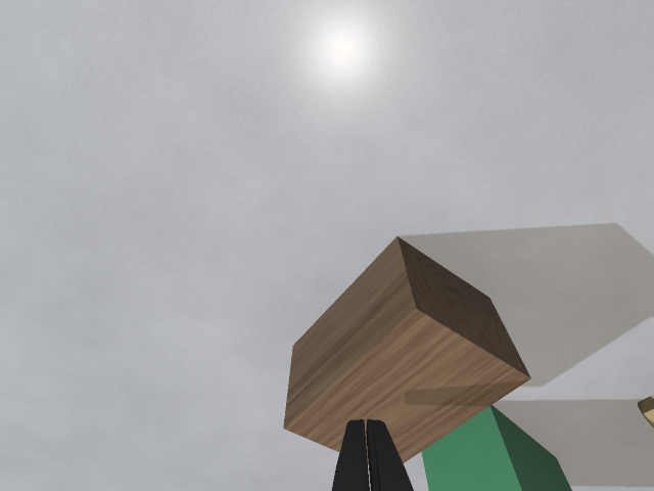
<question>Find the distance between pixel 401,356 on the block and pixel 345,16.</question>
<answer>~9.3 cm</answer>
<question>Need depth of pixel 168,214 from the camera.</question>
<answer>~13.3 cm</answer>
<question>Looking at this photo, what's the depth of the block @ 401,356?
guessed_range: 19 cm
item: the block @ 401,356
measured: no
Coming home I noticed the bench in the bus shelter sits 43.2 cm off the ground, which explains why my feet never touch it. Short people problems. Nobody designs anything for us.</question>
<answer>~11.4 cm</answer>
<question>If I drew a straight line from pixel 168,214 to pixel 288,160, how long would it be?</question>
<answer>~4.5 cm</answer>
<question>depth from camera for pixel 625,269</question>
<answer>~14.2 cm</answer>
